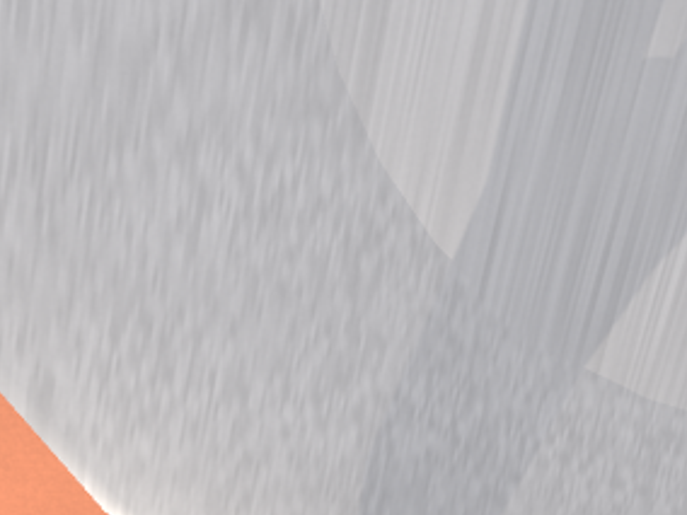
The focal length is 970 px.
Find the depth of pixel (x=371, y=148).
13.5 cm
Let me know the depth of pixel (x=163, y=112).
13.1 cm
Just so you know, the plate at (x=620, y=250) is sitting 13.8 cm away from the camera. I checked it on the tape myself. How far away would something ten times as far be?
138 cm
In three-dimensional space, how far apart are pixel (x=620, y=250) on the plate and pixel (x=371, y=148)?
3.9 cm
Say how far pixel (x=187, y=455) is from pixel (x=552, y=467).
5.4 cm
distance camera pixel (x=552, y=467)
14.5 cm
